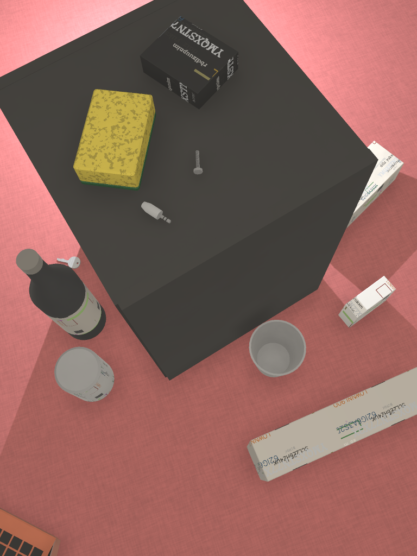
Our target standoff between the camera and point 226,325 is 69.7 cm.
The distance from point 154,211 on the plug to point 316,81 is 73.7 cm.
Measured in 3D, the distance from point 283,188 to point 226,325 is 31.6 cm.
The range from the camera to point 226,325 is 84.3 cm.
